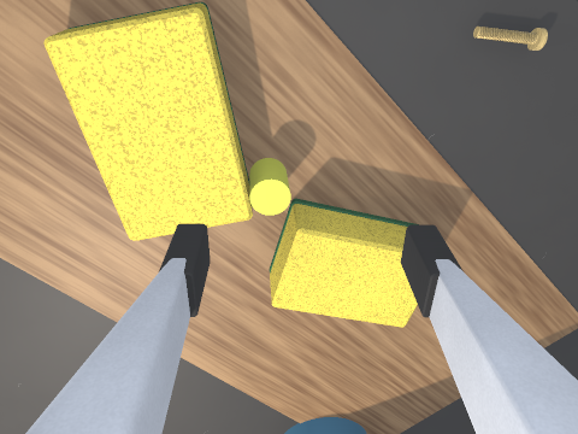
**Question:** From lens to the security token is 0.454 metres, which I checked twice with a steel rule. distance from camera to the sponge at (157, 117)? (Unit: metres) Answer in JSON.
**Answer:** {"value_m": 0.215}

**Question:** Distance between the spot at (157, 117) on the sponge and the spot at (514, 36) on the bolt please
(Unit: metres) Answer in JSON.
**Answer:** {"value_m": 0.194}

